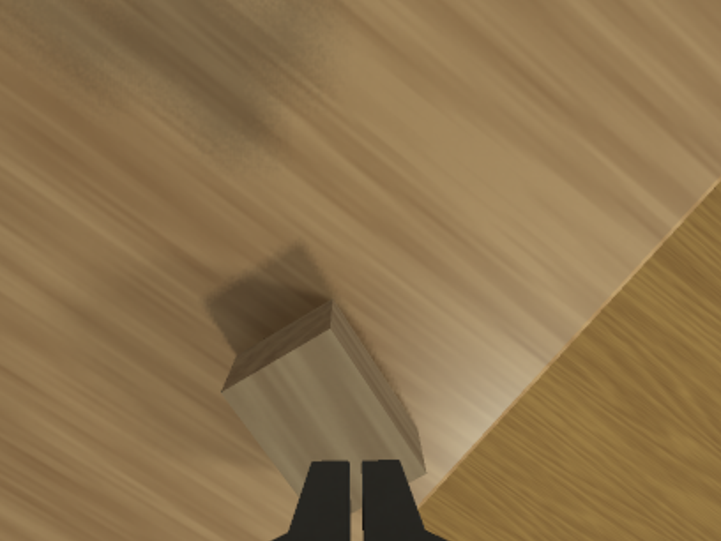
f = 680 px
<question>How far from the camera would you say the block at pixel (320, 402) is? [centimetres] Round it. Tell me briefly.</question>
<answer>The z-distance from the camera to the block at pixel (320, 402) is 15 centimeters.</answer>
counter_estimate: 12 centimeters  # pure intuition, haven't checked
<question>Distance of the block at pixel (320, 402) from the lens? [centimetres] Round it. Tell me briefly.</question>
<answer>The distance between the lens and the block at pixel (320, 402) is 15 centimeters.</answer>
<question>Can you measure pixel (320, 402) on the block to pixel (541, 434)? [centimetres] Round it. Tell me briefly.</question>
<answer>Taking depth into account, pixel (320, 402) on the block and pixel (541, 434) are 97 centimeters apart.</answer>
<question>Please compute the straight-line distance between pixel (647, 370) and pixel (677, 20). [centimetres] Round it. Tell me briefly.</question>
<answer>A straight line from pixel (647, 370) to pixel (677, 20) would be 97 centimeters long.</answer>
